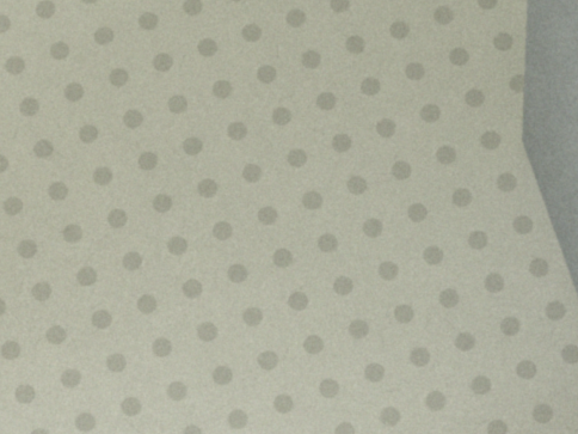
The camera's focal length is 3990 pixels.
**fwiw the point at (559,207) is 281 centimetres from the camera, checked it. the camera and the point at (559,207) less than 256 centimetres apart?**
No

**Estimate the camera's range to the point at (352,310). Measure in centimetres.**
287

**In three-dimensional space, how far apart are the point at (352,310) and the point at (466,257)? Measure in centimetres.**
9

